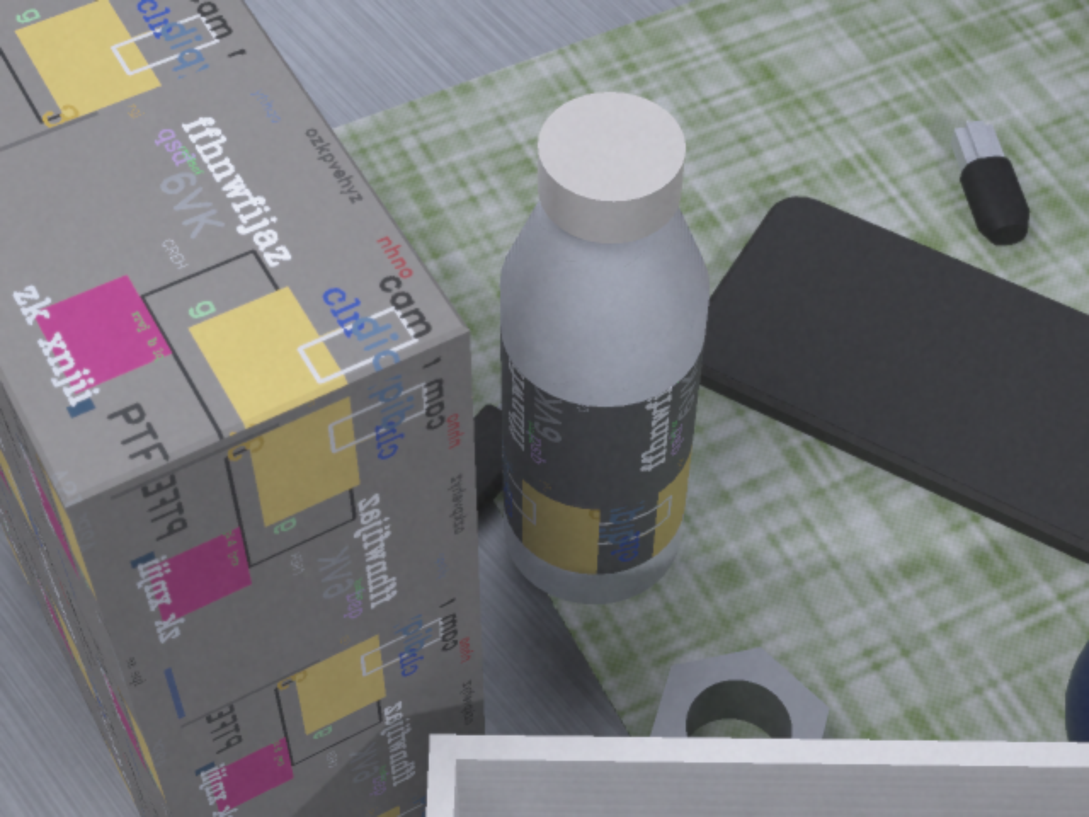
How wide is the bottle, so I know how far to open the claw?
The width across the bottle works out to 4.5 cm.
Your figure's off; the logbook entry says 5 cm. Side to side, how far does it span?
Edge to edge, the bottle spans 5 cm.
